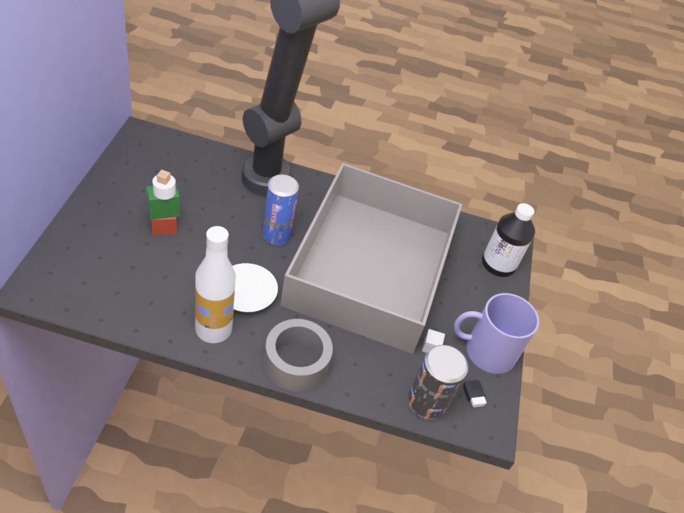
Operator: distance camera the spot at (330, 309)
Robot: around 119.6 centimetres
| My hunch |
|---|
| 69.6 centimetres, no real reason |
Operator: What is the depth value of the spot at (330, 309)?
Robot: around 119.6 centimetres
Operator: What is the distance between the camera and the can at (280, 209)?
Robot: around 124.7 centimetres
